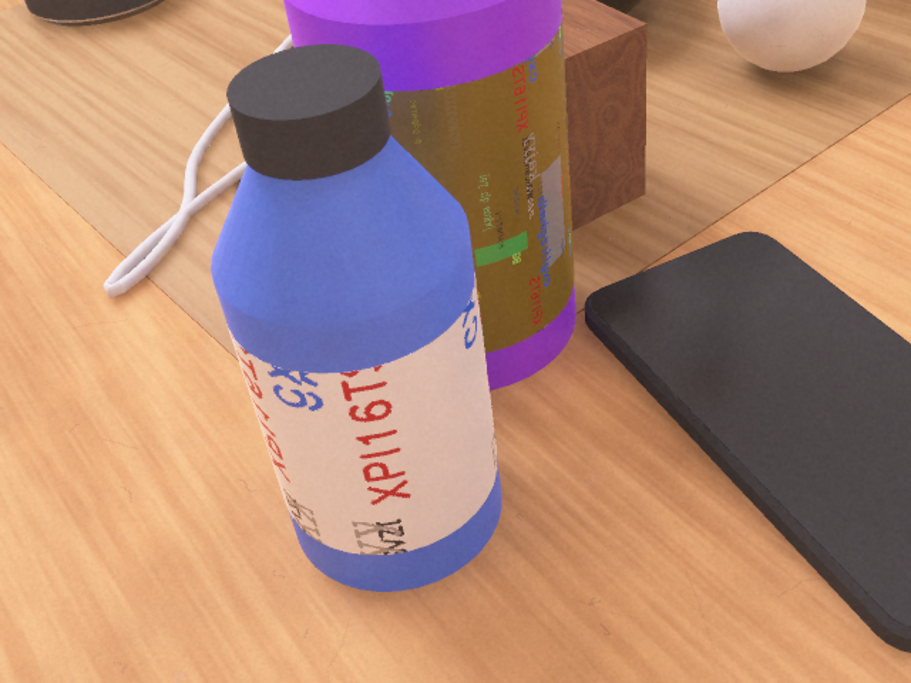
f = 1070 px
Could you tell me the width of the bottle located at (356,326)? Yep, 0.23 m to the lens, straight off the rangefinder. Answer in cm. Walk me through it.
Distance ≈ 23.0 cm, as given
Edge pixels: (236, 354), (474, 280)
Apparent span = sqrt((474 - 236)^2 + (354 - 280)^2) = 249 px
True span = distance * apparent span / focal length = 23.0 * 249 / 1070 = 5.4 cm
